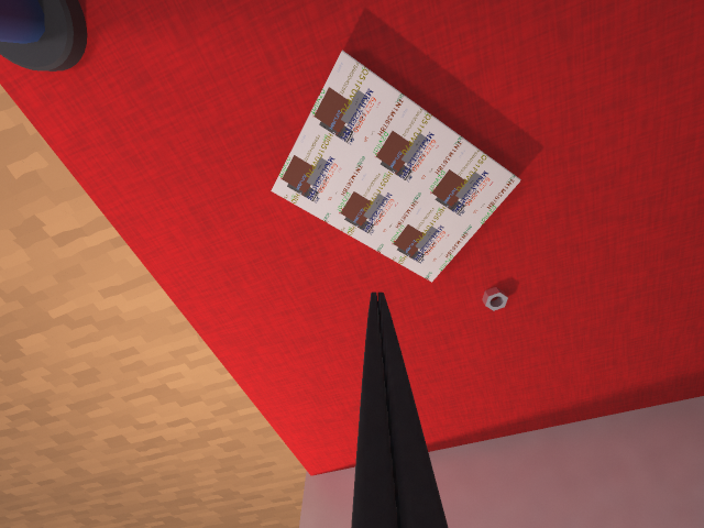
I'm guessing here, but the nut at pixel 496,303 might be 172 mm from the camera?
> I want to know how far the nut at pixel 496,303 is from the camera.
439 mm
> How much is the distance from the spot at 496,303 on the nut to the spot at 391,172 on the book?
233 mm
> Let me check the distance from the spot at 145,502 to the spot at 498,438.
2290 mm
